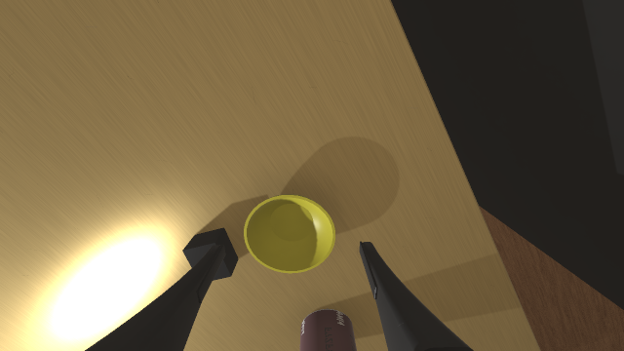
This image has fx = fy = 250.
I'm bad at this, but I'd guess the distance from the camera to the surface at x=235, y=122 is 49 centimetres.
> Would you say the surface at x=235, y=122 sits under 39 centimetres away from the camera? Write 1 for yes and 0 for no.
1
